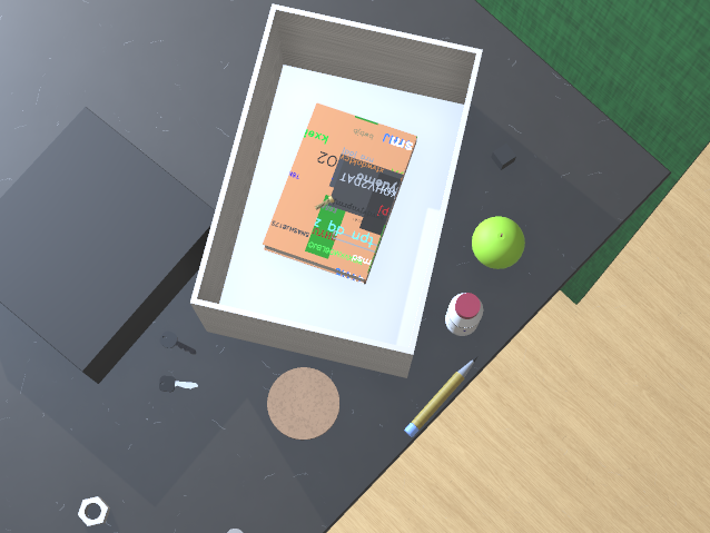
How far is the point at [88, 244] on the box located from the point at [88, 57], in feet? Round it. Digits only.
1

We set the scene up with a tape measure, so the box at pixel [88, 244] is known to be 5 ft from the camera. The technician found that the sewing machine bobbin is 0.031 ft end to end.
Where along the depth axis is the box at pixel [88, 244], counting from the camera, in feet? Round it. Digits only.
5

